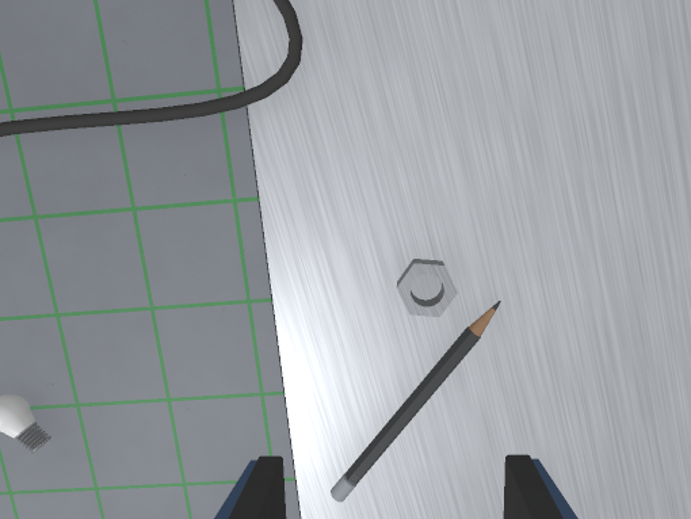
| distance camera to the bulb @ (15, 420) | 266 mm |
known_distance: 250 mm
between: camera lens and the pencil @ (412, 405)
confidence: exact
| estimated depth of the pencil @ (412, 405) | 250 mm |
